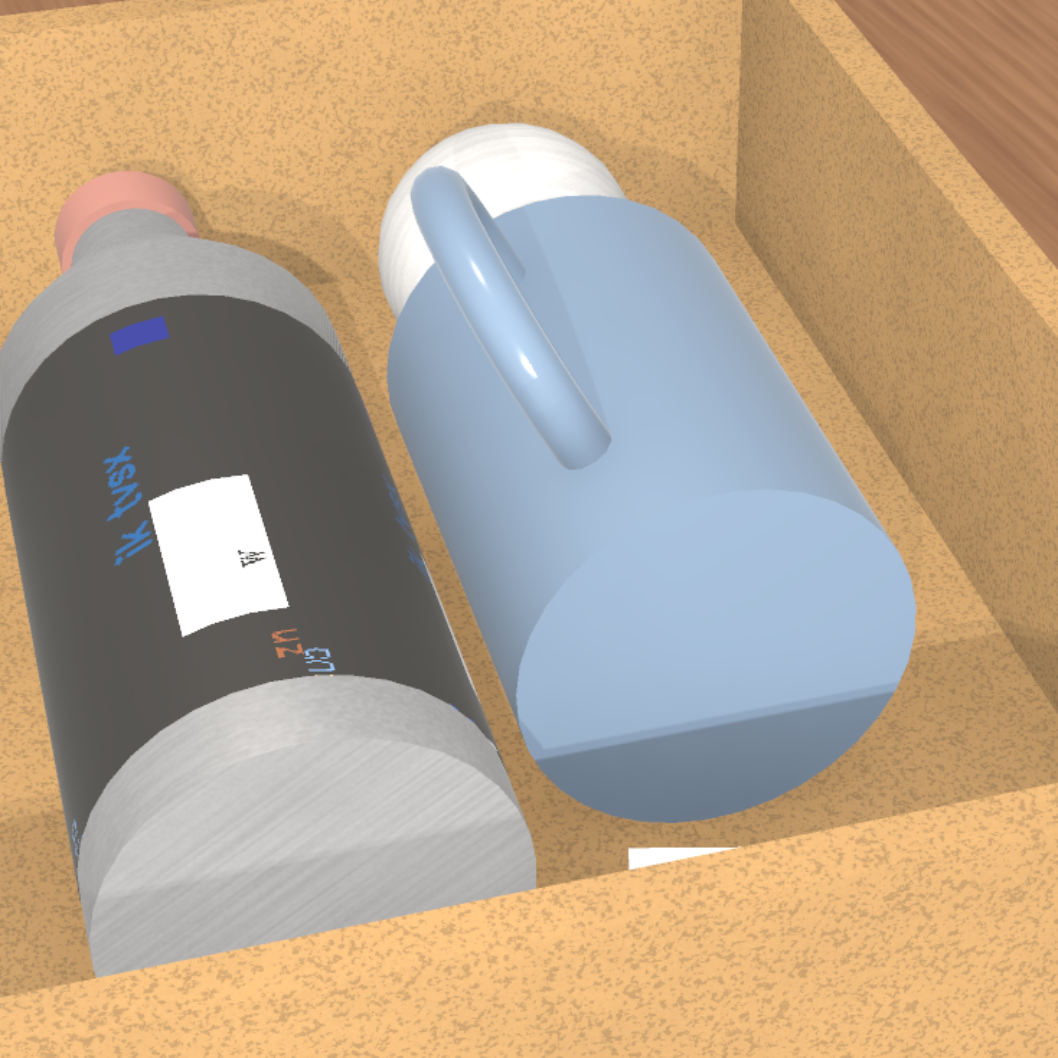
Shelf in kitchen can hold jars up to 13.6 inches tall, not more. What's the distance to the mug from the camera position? Roughly 16.6 inches from the viewpoint.
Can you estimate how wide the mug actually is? Around 2.7 inches across.
